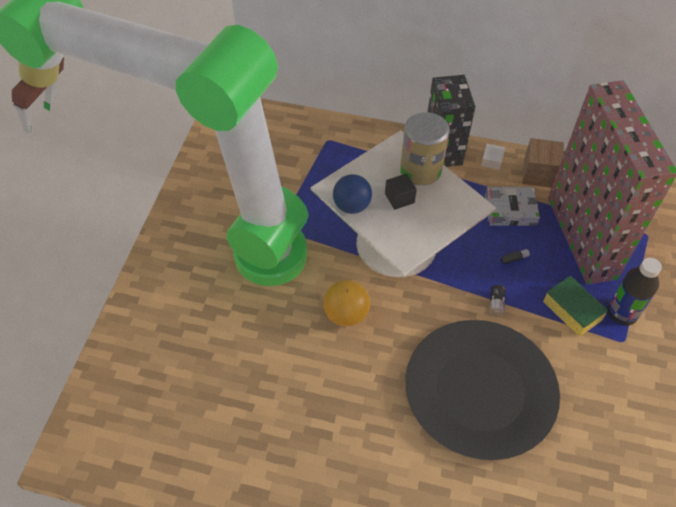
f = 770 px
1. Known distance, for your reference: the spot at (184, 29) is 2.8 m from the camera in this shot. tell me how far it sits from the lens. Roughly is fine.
2.8 m
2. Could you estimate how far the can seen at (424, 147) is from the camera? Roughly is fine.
1.2 m
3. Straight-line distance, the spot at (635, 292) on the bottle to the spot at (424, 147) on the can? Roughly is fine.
0.4 m
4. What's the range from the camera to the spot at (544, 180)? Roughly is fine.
1.5 m
